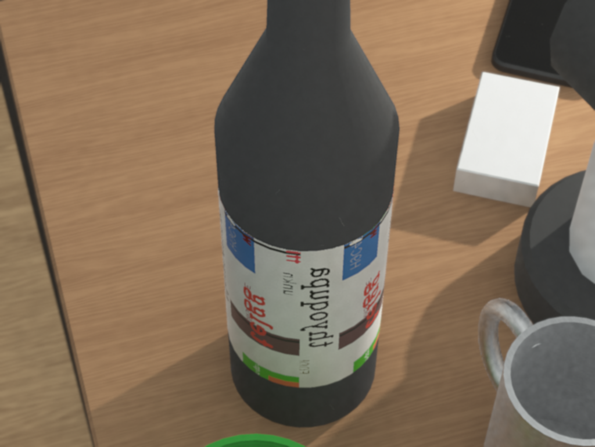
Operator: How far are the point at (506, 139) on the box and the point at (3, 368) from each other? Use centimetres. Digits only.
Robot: 115.9
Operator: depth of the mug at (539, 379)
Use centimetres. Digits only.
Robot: 62
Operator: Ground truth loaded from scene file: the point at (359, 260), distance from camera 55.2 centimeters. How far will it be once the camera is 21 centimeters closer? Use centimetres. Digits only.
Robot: 34.2
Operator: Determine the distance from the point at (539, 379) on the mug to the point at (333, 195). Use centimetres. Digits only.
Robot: 17.4
